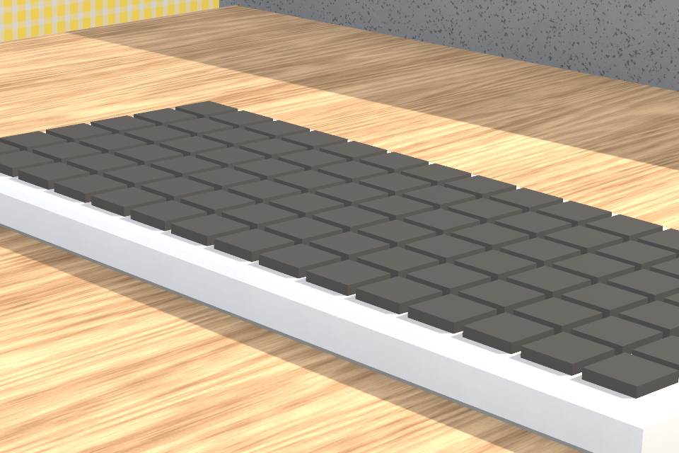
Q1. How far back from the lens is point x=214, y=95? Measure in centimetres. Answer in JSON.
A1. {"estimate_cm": 79.6}

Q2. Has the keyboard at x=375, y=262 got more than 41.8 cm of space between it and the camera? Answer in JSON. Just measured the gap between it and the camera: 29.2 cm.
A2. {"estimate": false}

